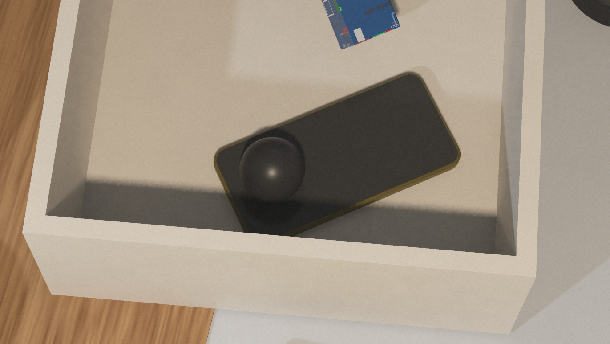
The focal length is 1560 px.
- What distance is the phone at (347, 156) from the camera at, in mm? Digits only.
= 1047
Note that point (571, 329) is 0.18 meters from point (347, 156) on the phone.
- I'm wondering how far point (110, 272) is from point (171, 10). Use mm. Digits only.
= 213
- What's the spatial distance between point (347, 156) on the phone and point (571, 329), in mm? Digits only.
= 180
